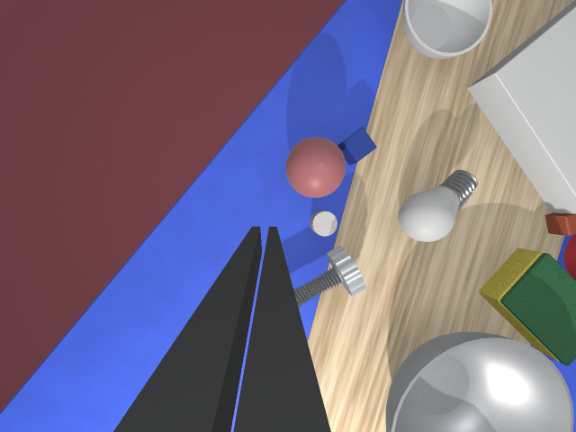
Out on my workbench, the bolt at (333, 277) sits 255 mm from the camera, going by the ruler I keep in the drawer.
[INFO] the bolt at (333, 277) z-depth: 255 mm.
